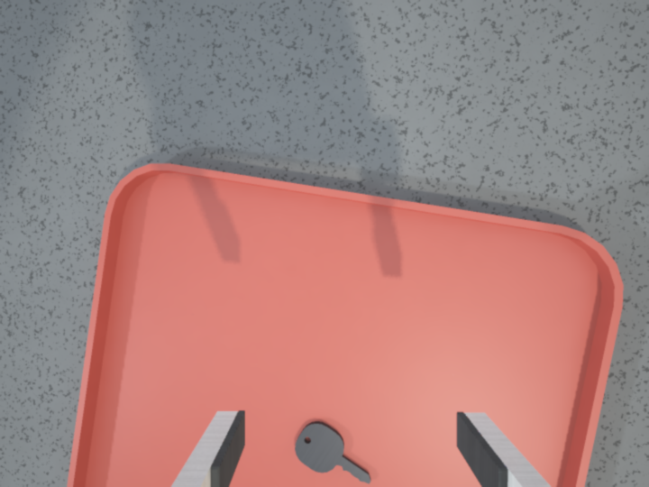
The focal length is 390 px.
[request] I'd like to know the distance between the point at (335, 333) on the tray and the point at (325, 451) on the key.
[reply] About 6.9 centimetres, straight-line.
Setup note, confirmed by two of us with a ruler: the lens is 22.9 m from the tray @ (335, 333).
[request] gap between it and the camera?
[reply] About 22.9 centimetres, going by the photo. Is 22.9 m a typo?
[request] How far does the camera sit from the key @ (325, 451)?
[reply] The key @ (325, 451) sits about 22.9 centimetres away.
